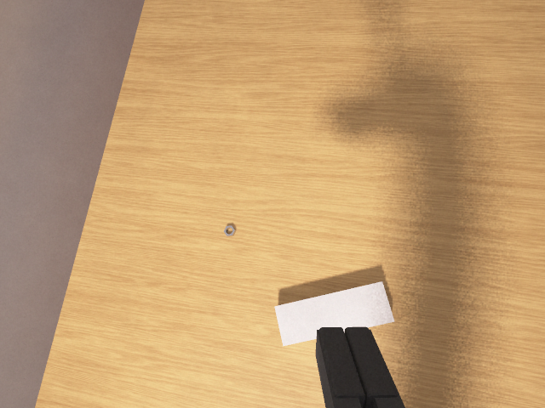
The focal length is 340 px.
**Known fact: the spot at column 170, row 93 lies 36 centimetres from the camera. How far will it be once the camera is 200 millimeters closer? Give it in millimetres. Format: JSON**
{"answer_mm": 160}

